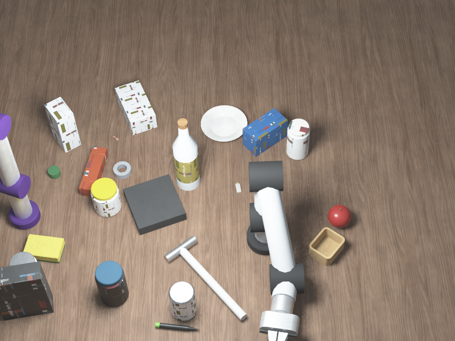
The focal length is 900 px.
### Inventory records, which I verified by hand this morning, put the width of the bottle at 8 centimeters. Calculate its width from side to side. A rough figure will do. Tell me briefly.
8 centimeters wide.

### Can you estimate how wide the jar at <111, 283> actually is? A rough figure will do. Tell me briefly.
9 centimeters wide.

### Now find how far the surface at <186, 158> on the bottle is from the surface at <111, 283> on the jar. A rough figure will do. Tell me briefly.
Straight line: 50 centimeters.

